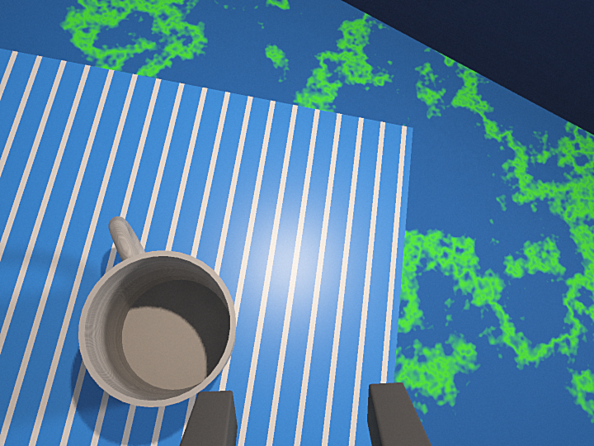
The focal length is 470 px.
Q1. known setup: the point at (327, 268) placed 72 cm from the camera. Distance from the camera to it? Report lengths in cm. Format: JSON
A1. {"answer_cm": 72}

